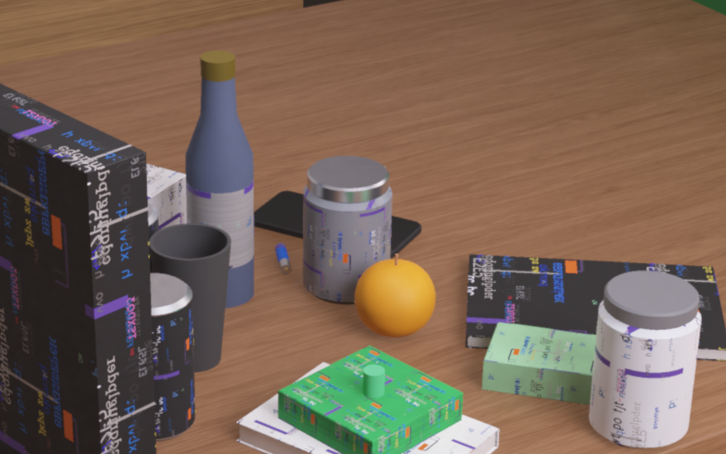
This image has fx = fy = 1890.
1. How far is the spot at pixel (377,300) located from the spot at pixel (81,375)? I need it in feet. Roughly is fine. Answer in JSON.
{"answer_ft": 1}
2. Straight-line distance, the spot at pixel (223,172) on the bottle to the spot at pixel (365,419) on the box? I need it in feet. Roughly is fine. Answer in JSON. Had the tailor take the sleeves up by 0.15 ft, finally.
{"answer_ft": 1}
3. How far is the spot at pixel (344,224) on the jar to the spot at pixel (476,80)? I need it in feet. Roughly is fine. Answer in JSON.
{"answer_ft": 2}
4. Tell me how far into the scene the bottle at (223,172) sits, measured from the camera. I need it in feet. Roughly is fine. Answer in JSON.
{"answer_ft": 5}
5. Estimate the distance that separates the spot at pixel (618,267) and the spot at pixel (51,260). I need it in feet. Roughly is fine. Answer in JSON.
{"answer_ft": 2}
